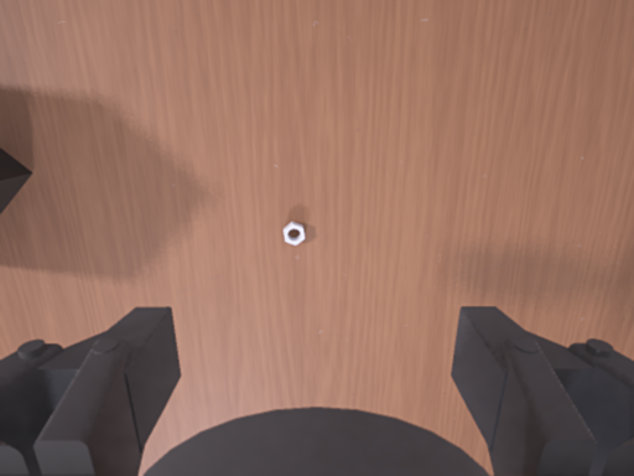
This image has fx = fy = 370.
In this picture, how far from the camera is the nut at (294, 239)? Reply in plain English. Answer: It's about 19.1cm away.
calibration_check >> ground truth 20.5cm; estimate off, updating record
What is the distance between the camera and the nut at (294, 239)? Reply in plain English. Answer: It's 20.5cm away.
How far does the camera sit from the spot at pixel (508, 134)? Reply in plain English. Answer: It's 19.7cm away.
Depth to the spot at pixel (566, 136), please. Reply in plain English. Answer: That's 19.9cm.
